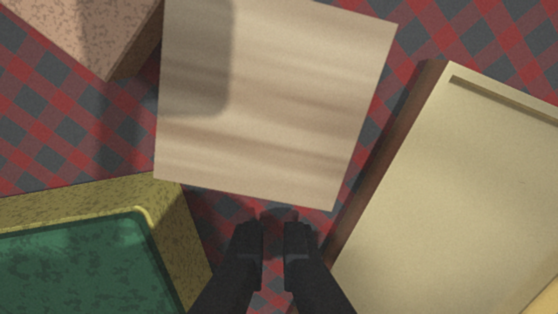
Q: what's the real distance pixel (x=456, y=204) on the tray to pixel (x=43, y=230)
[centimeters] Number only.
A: 16
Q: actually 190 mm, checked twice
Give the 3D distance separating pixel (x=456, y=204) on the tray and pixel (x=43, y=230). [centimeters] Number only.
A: 19
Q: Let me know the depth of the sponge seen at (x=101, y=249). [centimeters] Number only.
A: 10.4
